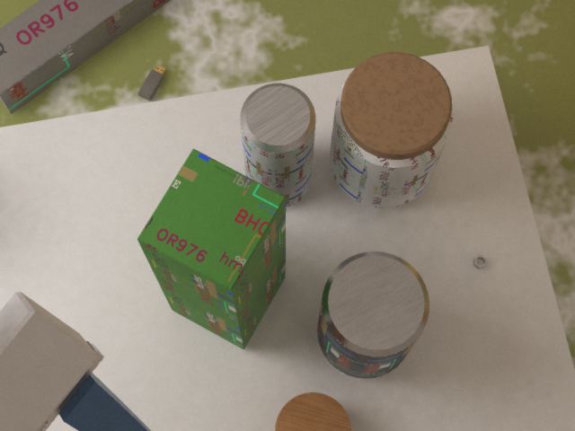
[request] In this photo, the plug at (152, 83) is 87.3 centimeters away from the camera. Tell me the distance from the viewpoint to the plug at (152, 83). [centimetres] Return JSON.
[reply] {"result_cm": 87.3}
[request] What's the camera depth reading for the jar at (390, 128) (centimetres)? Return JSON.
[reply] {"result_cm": 73.8}
